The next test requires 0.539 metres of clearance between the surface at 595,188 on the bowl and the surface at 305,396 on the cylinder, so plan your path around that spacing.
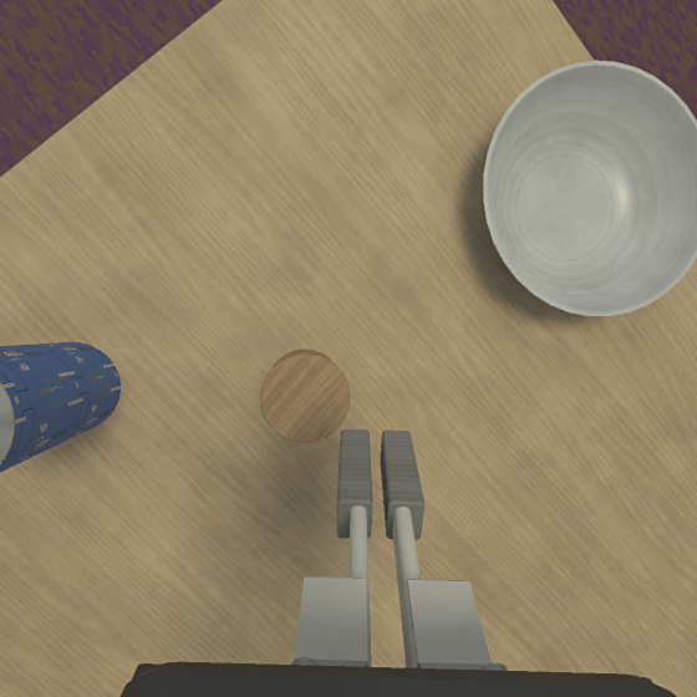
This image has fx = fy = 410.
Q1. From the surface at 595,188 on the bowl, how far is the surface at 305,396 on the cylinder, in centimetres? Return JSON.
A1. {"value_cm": 29.3}

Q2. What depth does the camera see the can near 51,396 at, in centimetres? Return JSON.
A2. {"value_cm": 21.8}

